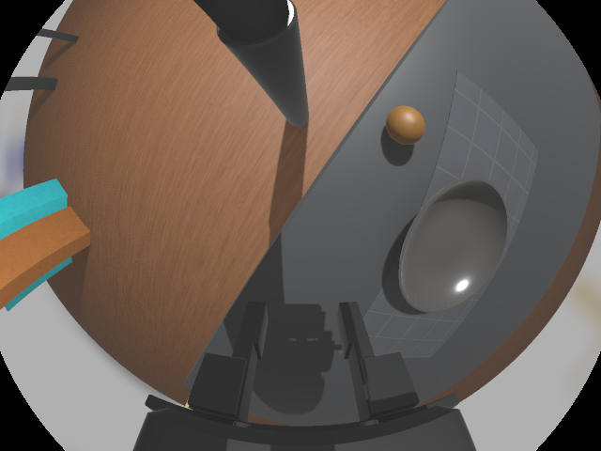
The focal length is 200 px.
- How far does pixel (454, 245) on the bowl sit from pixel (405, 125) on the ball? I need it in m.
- approximately 0.177 m
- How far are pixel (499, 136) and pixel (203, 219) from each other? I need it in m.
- approximately 1.064 m
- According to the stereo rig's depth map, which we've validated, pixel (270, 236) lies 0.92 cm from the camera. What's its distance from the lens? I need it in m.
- That 0.92 cm doesn't fit this picture. I'd estimate 0.92 m.
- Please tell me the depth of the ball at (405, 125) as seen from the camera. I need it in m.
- approximately 0.148 m
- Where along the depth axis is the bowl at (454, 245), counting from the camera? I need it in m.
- approximately 0.218 m
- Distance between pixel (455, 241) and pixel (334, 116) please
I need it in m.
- approximately 0.69 m
